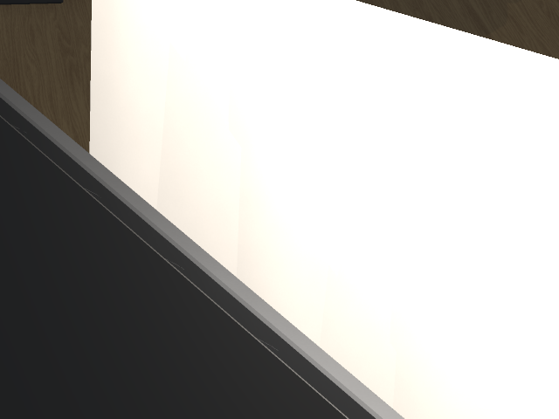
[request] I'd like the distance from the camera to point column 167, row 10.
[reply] Roughly 118cm
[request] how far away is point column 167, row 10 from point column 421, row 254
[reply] Roughly 17cm
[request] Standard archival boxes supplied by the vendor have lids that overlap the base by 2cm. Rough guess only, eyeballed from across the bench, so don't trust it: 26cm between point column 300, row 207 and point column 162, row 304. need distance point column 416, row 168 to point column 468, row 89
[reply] Roughly 5cm
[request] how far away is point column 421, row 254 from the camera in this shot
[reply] Roughly 113cm
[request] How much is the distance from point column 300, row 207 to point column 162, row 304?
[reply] Roughly 25cm
